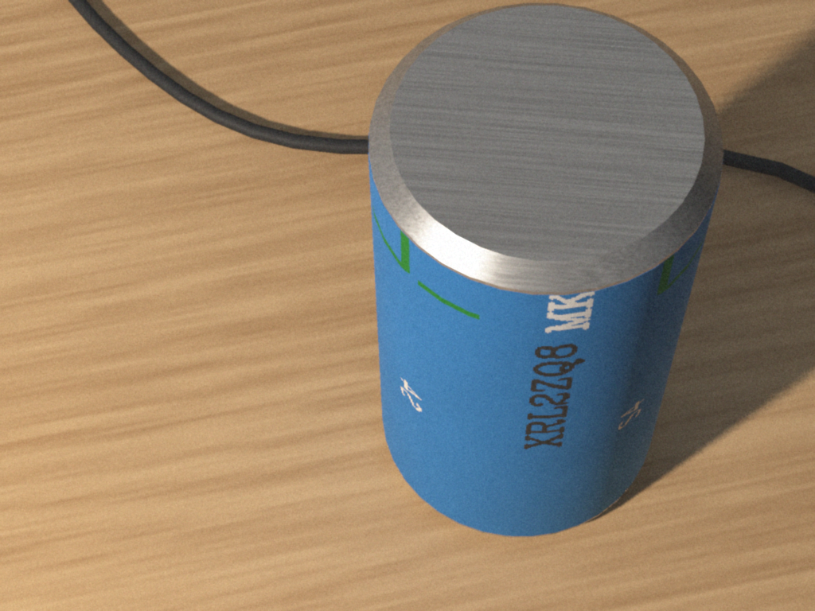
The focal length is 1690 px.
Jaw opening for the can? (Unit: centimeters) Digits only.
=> 6.5
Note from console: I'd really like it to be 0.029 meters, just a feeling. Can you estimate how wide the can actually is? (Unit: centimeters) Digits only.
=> 6.5
